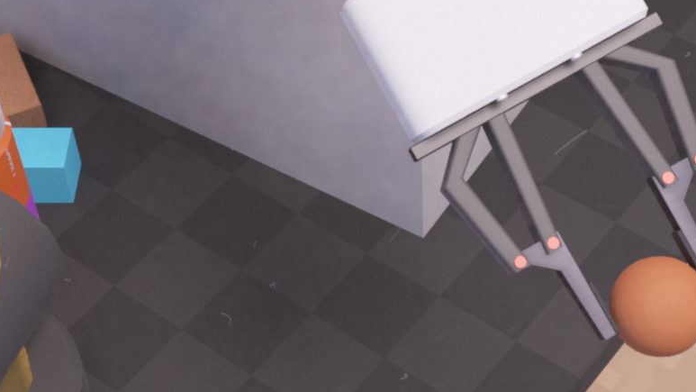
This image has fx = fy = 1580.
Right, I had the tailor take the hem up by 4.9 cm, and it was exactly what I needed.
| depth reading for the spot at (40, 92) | 112 cm |
